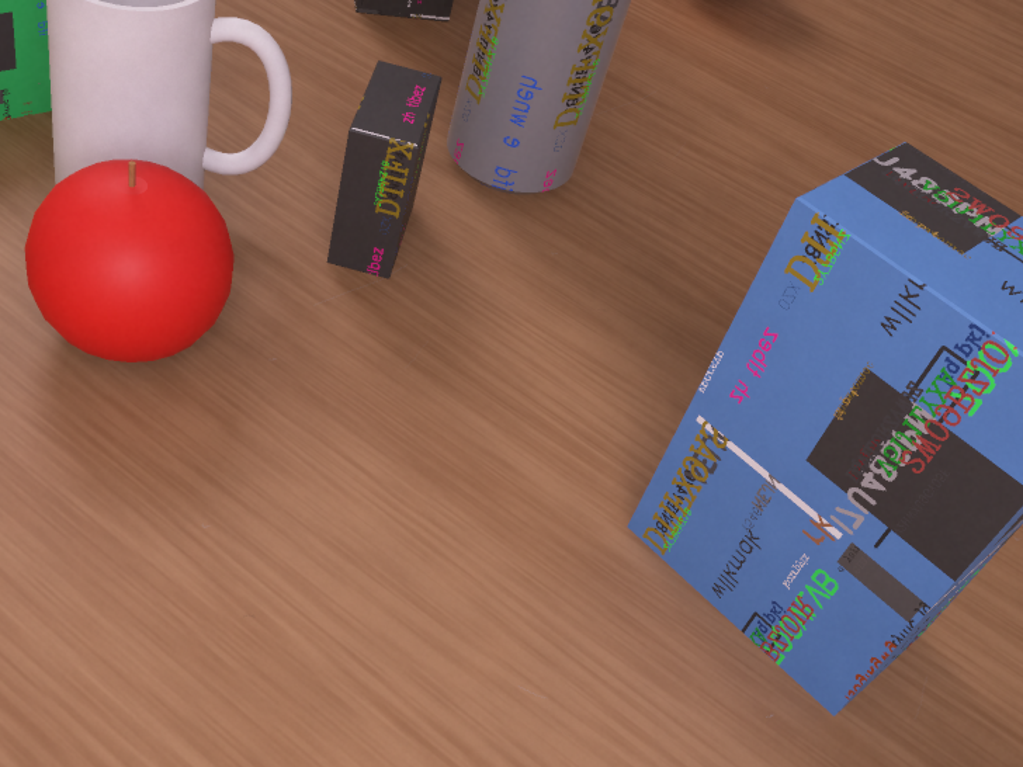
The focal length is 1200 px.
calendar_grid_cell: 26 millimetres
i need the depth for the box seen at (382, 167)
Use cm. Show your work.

Actual size ≈ 9.3 cm
Opposite edges: (358, 270), (403, 67)
Size in the image = √((403 − 358)² + (270 − 67)²) = 208 px
Depth = focal length × actual size / size in the image = 1200 × 9.3 / 208 = 53.7 cm
